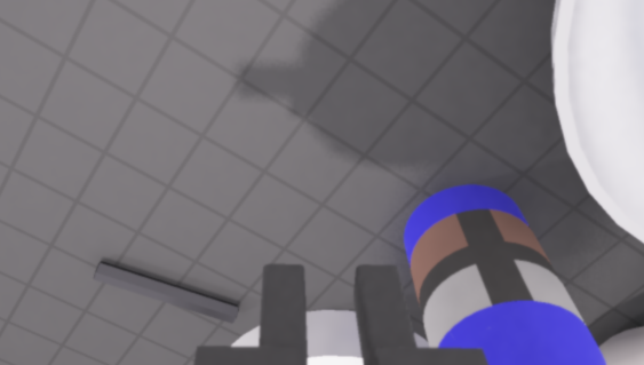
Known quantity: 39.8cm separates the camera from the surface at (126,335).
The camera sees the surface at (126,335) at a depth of 39.8cm.
